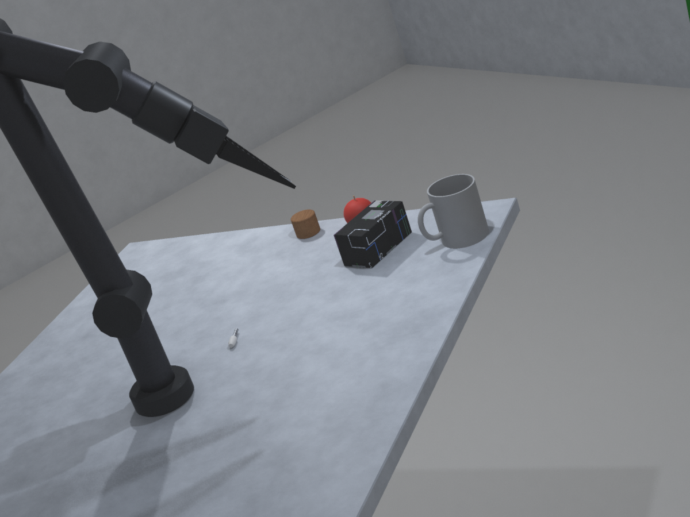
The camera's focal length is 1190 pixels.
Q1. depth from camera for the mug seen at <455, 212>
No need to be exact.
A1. 2.1 meters

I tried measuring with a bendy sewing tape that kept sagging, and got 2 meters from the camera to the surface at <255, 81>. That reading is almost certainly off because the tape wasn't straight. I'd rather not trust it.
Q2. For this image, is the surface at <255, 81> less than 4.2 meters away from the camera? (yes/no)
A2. No

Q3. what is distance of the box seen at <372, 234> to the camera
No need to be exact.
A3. 2.1 meters

